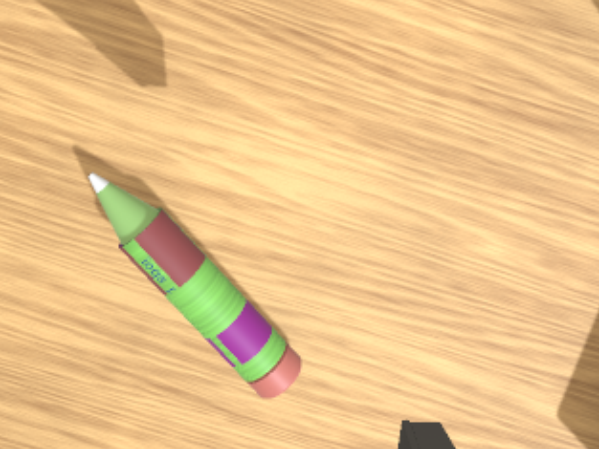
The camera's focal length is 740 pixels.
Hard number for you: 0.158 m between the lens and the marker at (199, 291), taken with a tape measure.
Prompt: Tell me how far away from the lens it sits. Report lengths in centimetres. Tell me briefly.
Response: No need to estimate: it's 15.8 cm.

